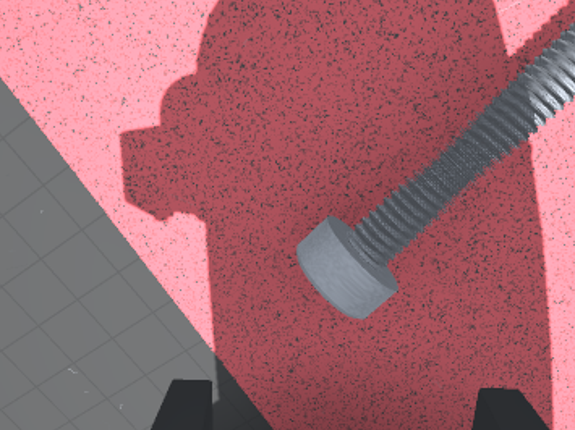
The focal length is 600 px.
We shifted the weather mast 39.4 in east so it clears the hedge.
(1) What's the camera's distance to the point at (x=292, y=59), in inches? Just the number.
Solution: 8.7
